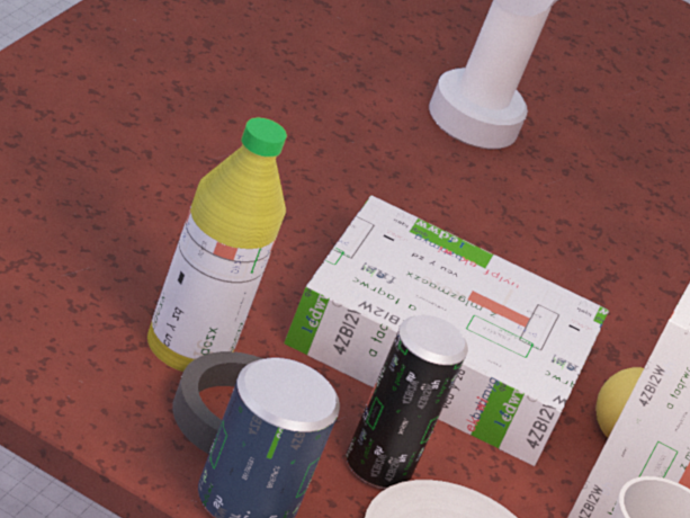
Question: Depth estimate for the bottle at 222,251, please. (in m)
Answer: 1.7

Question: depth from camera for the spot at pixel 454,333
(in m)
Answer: 1.6

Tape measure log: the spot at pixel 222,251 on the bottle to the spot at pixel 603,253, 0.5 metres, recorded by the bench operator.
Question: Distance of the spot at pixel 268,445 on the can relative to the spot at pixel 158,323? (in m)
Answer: 0.2

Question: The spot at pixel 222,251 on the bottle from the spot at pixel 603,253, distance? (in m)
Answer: 0.5

